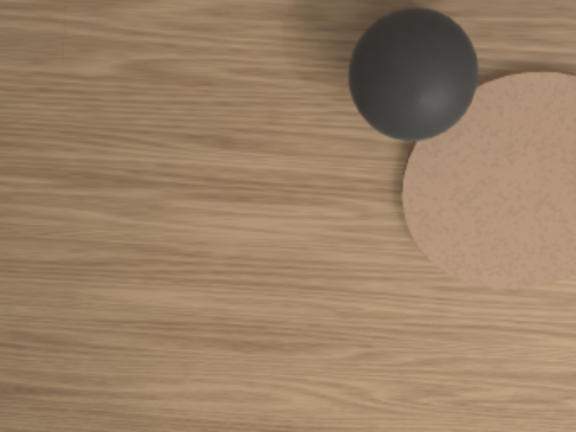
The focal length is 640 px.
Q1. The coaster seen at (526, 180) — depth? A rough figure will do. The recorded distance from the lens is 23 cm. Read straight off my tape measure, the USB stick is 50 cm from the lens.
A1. 23 cm

